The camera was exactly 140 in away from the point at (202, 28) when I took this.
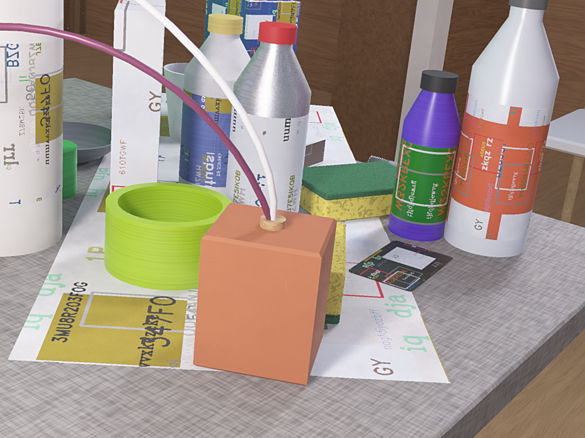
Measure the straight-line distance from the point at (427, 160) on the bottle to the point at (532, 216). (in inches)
5 in

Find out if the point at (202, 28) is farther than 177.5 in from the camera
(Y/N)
N

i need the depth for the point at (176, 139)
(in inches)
28 in

